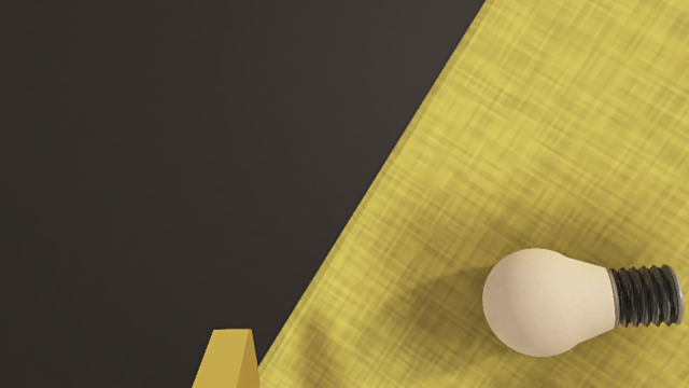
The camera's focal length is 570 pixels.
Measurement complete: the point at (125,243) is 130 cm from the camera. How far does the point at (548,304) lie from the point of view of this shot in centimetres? 11.3 cm
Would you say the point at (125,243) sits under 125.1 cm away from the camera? Nope
